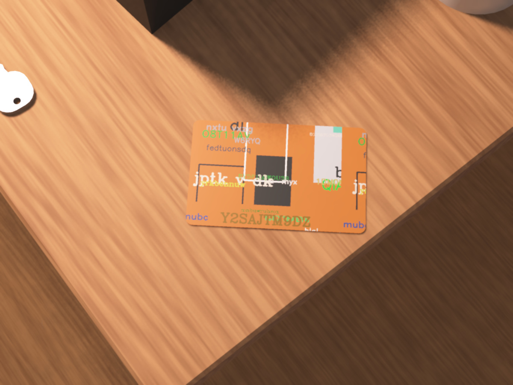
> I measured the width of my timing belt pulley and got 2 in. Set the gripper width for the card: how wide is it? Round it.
Approx. 2 in.
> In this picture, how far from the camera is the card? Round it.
Approx. 15 in.
